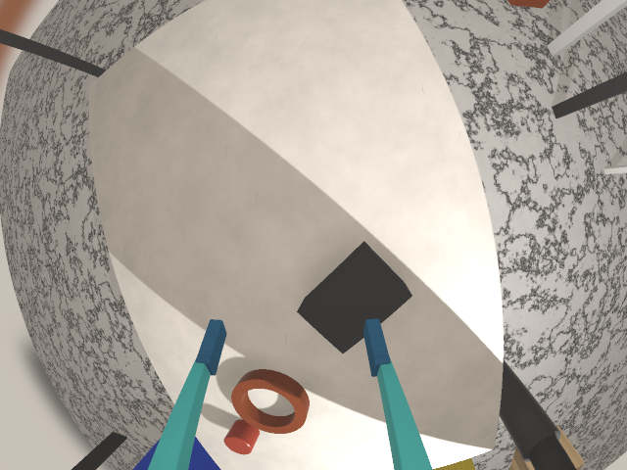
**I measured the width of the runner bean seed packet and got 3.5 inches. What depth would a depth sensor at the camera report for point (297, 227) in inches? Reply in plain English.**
Roughly 11.3 inches.

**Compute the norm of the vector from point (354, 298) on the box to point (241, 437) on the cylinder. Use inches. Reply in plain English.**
~11.2 inches

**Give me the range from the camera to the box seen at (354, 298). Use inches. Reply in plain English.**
Around 9.6 inches.

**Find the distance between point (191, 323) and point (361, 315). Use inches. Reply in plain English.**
Somewhere around 9.3 inches.

